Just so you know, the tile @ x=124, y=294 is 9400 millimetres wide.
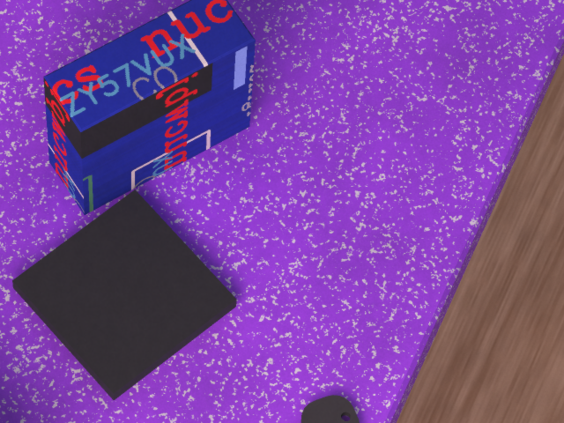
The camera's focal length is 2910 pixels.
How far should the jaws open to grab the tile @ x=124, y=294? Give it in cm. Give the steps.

9400 millimetres can't be right, so I'll go by the picture.
Distance from the camera ≈ 117.5 cm
Edges: (65, 346), (182, 241)
Apparent size = √((182 - 65)² + (346 - 241)²) = 157 px
True size = distance from the camera · apparent size / focal length = 117.5 · 157 / 2910 = 6.3 cm
